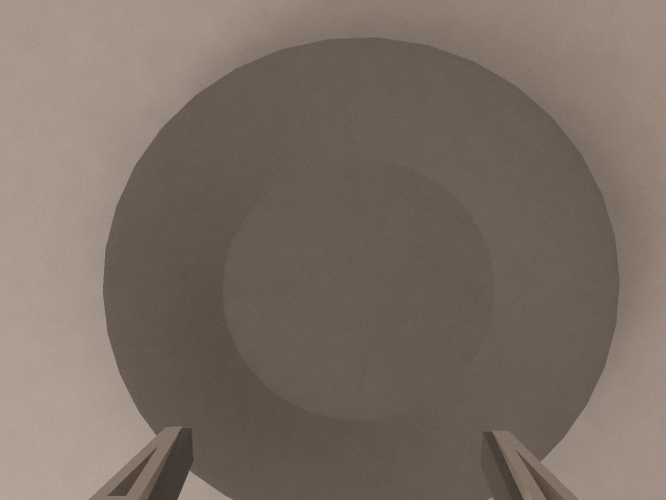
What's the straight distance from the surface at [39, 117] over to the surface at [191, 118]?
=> About 0.058 metres.
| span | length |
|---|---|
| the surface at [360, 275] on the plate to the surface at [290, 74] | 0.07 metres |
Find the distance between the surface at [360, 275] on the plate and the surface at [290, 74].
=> 0.07 metres.
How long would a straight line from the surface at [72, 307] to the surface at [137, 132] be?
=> About 0.067 metres.
